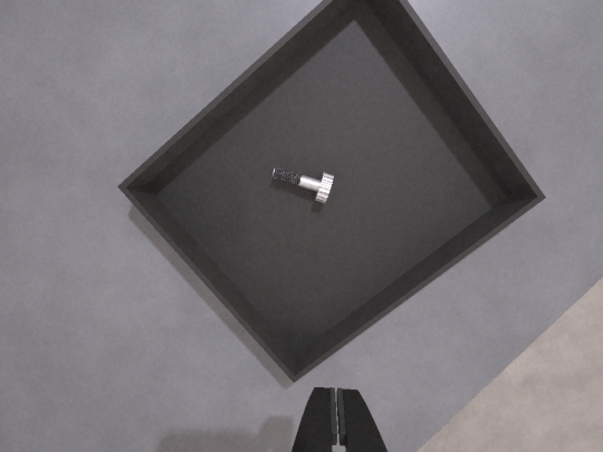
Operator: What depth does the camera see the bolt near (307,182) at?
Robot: 25 cm from the camera.
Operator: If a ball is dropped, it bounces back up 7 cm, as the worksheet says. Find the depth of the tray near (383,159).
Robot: It's about 26 cm away.
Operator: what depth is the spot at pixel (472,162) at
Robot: 25.9 cm or so.
